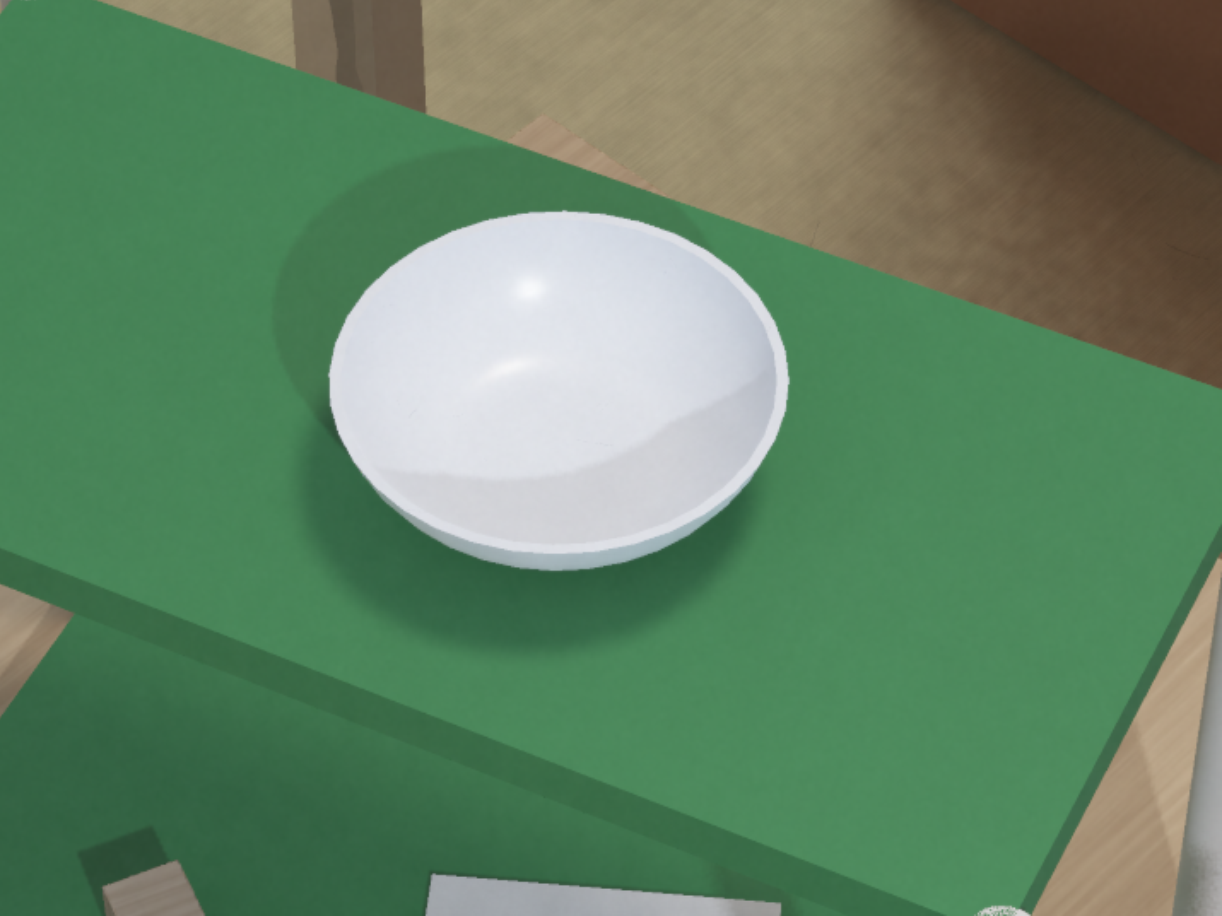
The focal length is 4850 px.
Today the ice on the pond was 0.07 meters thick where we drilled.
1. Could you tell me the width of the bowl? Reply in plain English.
The width across the bowl works out to 0.12 meters.
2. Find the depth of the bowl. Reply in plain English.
The camera sees the bowl at a depth of 1.29 meters.
